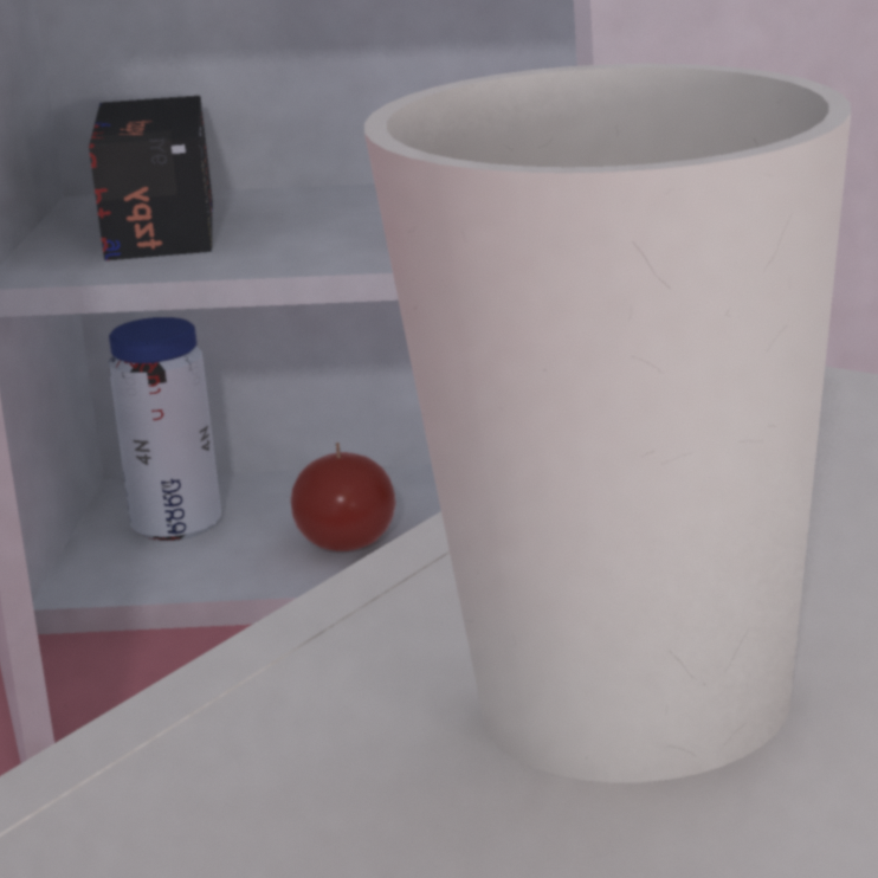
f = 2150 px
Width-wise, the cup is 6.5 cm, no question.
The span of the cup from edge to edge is 6.5 cm.
